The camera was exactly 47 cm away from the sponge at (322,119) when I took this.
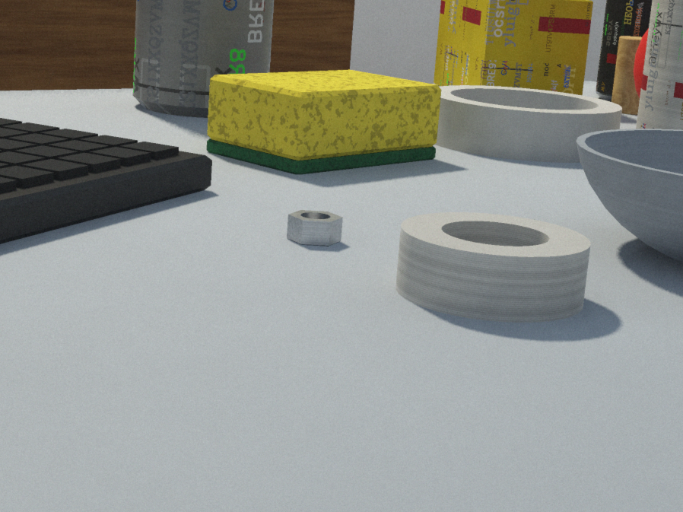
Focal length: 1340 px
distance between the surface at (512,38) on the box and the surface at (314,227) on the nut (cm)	34
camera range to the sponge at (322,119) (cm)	47
